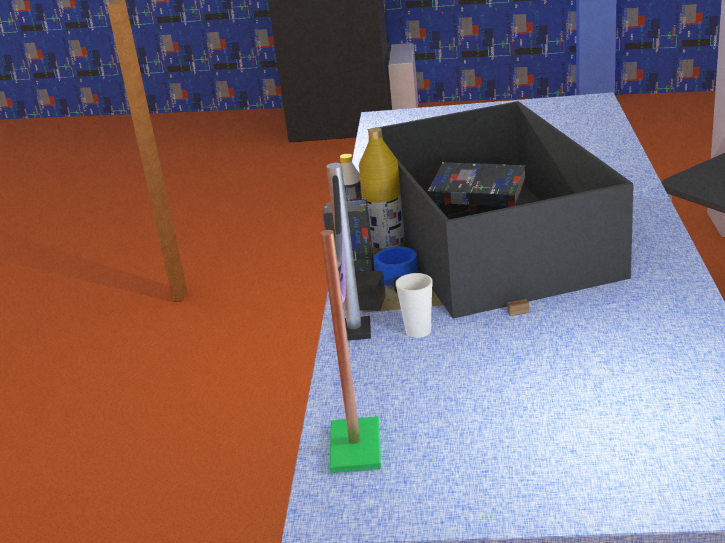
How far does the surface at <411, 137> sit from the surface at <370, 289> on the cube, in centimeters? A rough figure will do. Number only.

57

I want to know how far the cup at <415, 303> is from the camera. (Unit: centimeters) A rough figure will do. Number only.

191

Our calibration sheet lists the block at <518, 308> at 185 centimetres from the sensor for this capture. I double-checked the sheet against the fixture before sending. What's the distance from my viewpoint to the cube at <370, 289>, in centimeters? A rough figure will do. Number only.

191

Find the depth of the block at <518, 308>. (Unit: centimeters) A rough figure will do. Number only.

185

